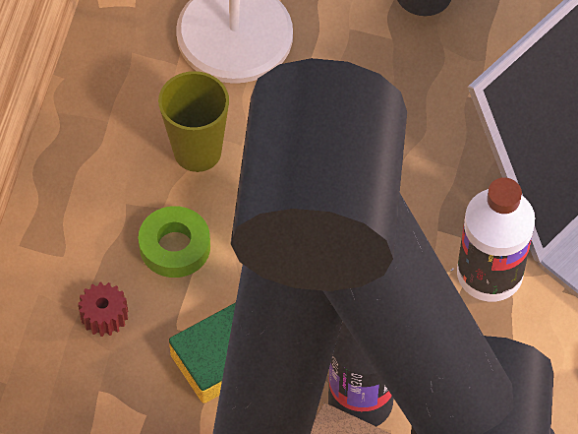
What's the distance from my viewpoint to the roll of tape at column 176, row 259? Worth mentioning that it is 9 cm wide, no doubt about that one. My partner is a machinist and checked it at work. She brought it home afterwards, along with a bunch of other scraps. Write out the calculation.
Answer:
True size = 9.0 cm (as stated)
Endpoints: (139, 241), (209, 241)
Apparent size = 209 - 139 = 70 px
Focal length: about 2000 px
Depth = focal length * true size / apparent size = 2000 * 9.0 / 70 = 257.1 cm
